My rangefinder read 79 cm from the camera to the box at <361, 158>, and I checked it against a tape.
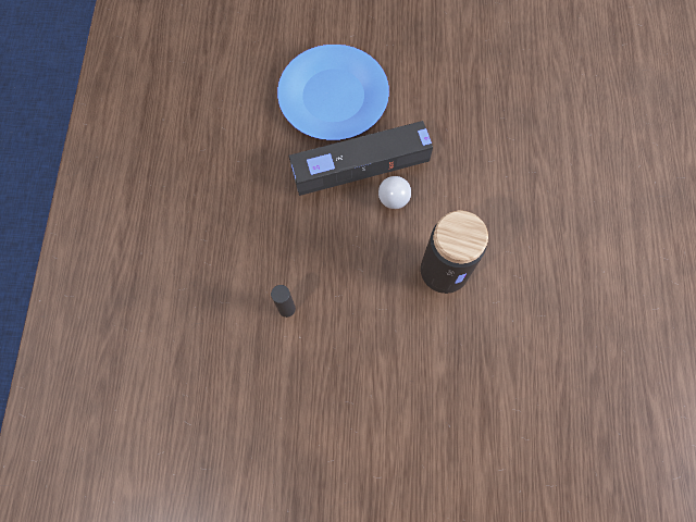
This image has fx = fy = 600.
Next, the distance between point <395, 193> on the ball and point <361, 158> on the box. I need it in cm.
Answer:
6.7
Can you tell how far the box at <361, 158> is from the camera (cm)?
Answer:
79
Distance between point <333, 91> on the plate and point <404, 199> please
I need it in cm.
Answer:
21
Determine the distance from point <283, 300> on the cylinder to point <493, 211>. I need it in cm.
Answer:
31.6
